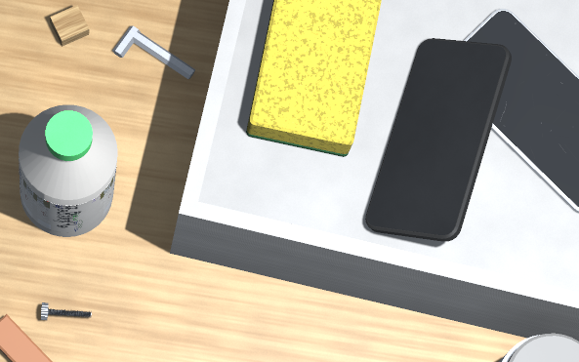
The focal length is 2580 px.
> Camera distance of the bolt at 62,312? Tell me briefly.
Seen from the camera, the bolt at 62,312 lies at a depth of 5.8 feet.
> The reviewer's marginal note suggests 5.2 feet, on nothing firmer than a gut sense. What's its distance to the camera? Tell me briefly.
In camera coordinates, the bolt at 62,312 has a depth of 5.8 feet.
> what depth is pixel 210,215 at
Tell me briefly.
The camera sees pixel 210,215 at a depth of 5.5 feet.
